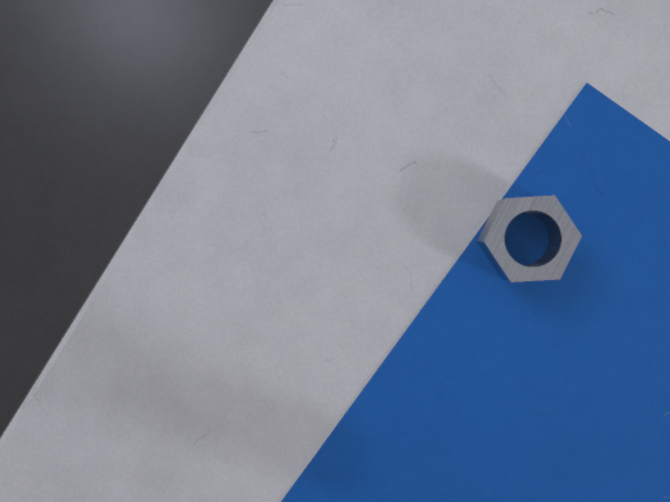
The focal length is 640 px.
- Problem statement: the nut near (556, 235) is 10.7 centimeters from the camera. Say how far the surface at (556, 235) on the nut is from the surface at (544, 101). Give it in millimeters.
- 24 mm.
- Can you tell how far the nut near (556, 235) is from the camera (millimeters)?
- 107 mm.
